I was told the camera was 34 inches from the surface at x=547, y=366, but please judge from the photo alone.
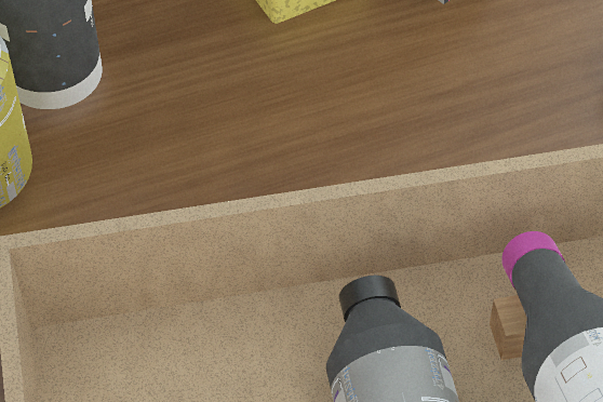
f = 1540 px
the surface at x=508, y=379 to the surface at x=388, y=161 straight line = 6.3 inches
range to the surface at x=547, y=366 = 27.3 inches
